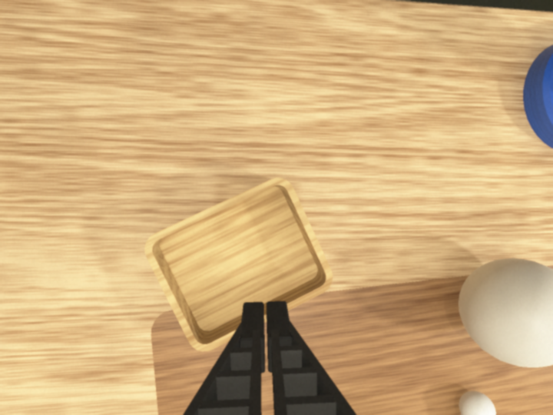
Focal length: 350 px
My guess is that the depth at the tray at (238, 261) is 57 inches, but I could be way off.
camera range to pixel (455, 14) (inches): 10
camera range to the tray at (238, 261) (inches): 10
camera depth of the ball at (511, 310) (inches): 8
